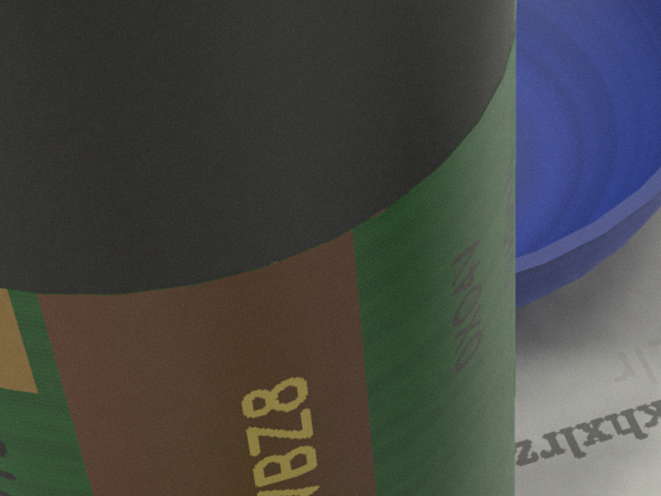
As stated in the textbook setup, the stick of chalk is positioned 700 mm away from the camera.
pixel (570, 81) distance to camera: 391 mm
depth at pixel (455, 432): 211 mm
